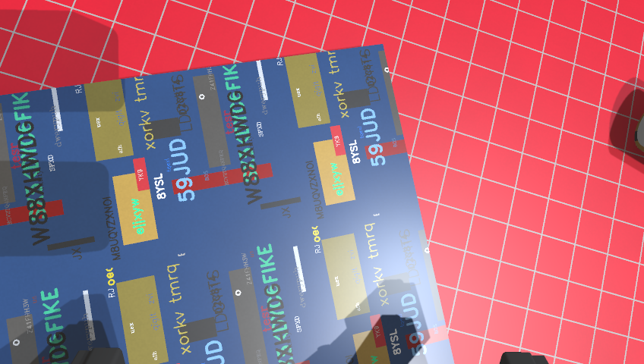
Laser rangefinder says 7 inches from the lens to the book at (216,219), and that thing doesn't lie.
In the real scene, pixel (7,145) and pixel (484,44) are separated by 8 inches, point to point.
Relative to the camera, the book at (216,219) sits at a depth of 7 inches.
